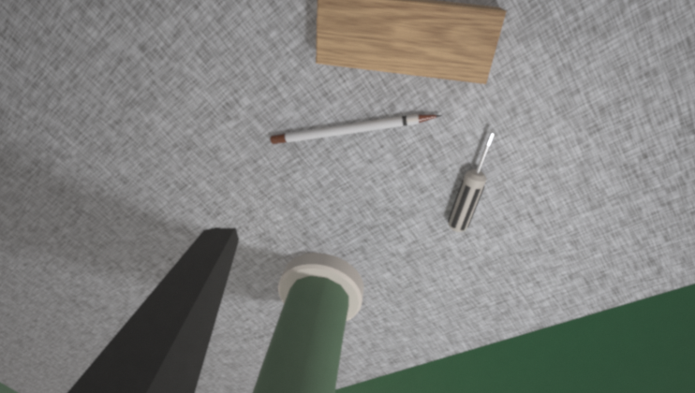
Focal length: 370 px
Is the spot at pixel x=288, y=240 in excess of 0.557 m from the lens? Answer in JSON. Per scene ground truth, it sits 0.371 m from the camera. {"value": false}
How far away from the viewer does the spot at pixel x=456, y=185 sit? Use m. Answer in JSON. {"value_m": 0.309}
